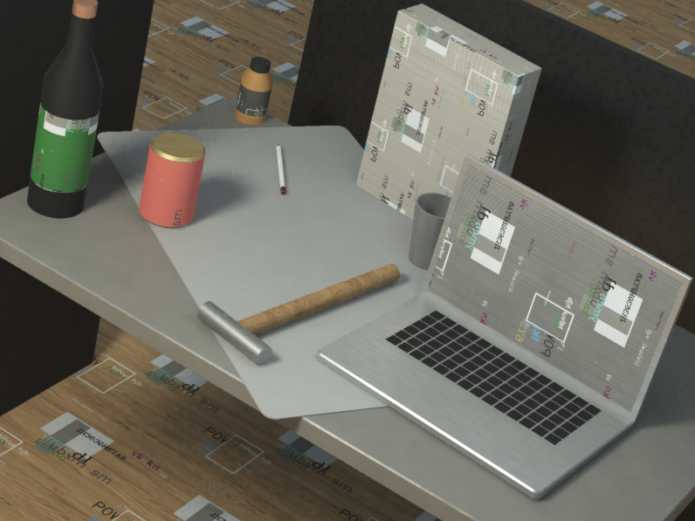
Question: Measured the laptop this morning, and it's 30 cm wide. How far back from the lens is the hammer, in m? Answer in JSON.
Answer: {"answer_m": 2}

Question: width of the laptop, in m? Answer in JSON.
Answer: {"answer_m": 0.3}

